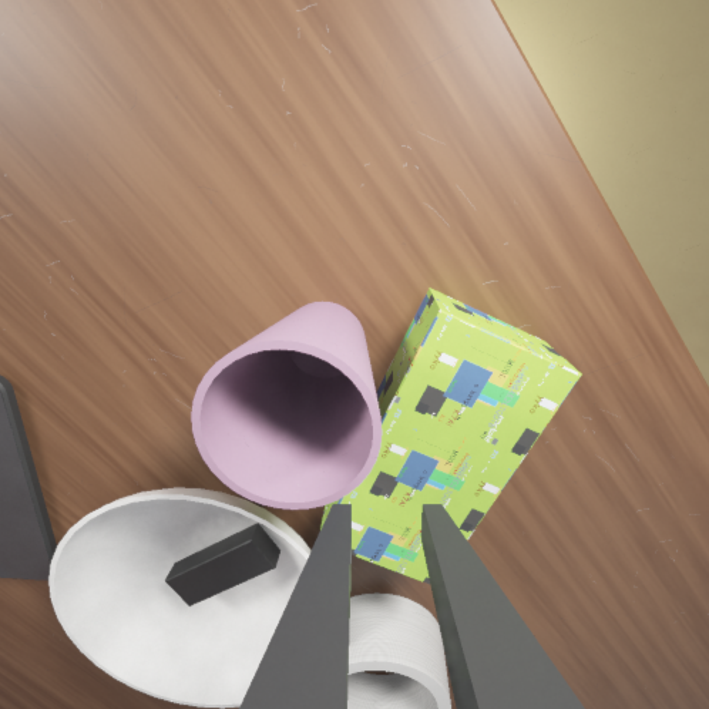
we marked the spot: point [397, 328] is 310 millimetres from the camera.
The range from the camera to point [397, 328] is 310 millimetres.
